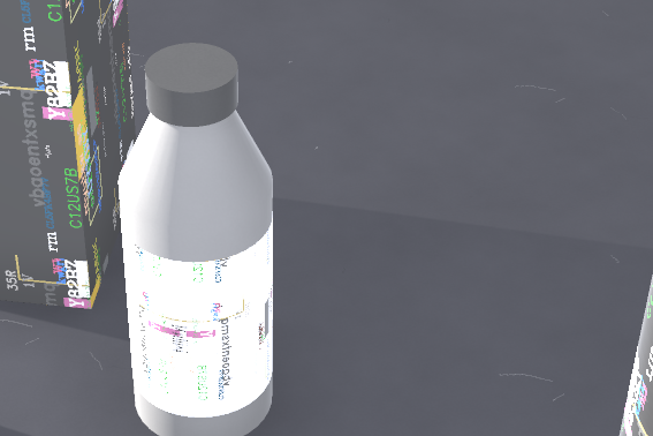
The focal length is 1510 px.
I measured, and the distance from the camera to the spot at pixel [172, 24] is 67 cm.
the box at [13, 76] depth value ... 46 cm.
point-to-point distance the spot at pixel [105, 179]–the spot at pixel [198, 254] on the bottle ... 11 cm.
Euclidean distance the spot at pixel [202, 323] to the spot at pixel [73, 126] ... 8 cm.
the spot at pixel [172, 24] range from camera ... 67 cm.
